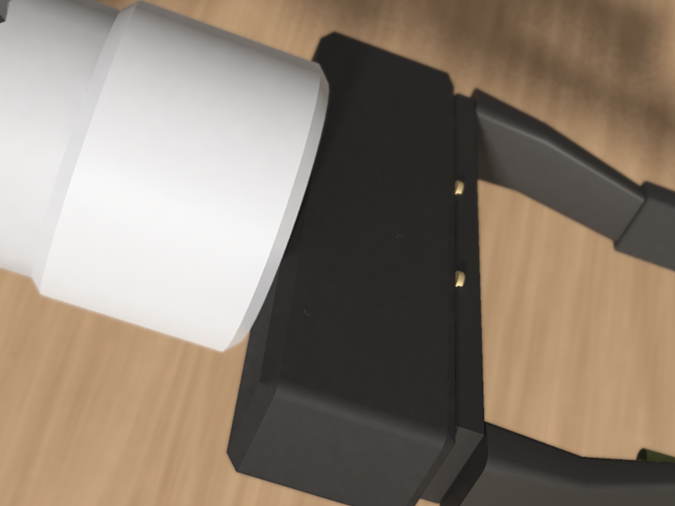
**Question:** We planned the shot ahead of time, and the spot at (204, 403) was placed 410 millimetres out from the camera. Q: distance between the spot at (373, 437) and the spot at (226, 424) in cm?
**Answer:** 21.4

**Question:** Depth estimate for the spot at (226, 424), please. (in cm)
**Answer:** 40.6

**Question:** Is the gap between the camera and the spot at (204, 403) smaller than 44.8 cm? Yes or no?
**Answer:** yes

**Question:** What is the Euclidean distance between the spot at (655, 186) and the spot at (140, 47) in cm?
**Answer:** 13.5

